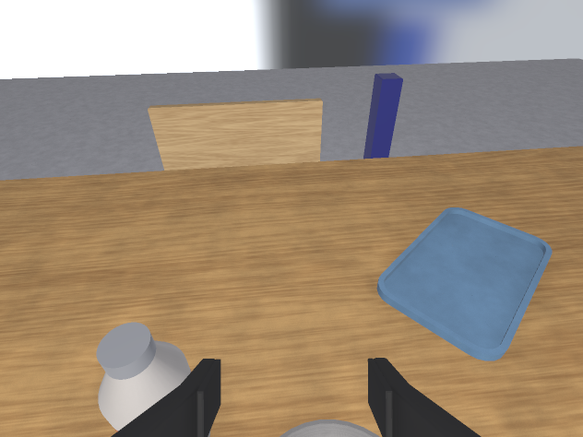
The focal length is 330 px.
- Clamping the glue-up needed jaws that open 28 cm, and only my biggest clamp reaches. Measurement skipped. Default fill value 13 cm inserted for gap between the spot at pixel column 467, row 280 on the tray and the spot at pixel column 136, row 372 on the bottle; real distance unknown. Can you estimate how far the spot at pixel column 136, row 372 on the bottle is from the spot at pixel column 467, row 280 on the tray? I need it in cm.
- 38.3 cm
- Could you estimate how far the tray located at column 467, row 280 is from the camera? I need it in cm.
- 41.2 cm
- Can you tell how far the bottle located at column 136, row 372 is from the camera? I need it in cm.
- 19.1 cm
